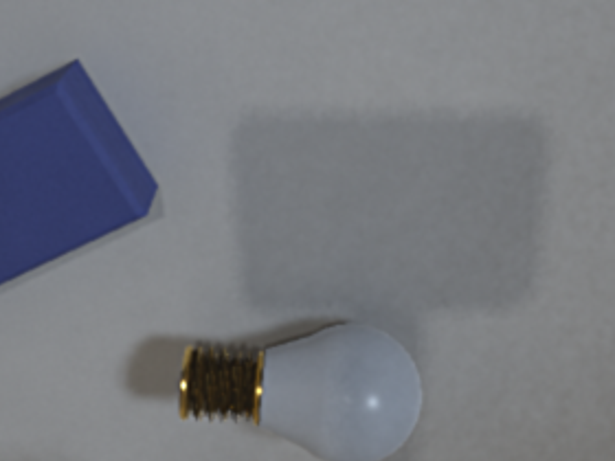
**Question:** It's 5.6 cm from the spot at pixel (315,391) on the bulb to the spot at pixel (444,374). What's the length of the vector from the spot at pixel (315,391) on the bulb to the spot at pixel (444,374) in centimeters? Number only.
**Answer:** 5.6

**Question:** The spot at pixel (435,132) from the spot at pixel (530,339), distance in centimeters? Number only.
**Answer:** 7.4

